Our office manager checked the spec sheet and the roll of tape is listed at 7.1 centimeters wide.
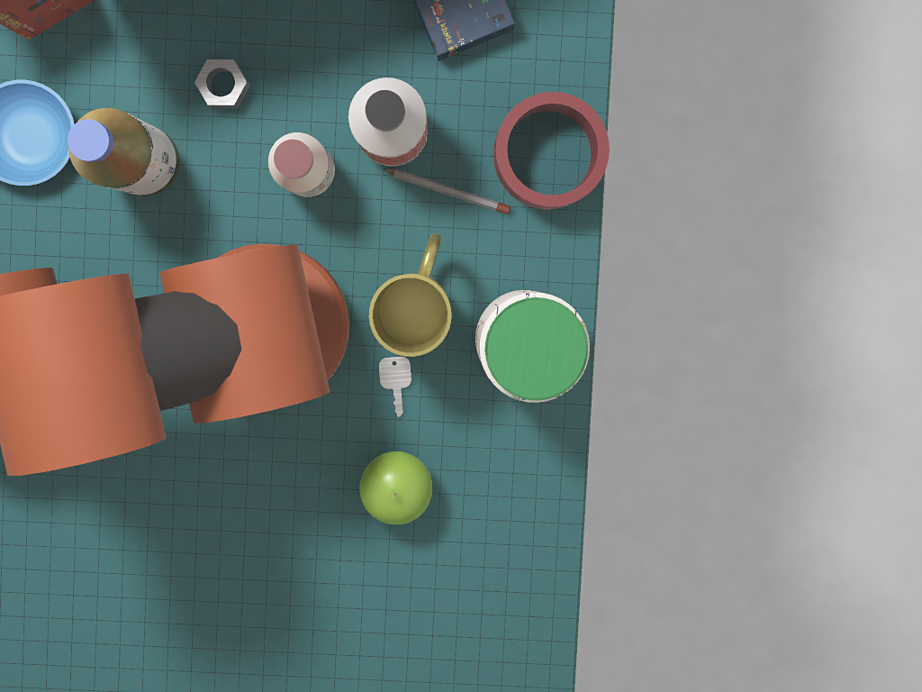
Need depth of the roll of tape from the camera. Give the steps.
Physical span = 7.1 cm (your figure)
Edges: (508, 193), (592, 109)
Apparent span = sqrt((592 - 508)**2 + (193 - 109)**2) = 119 px
Focal length ~ 1220 px
Distance = focal length * physical span / apparent span = 1220 * 7.1 / 119 = 72.8 cm
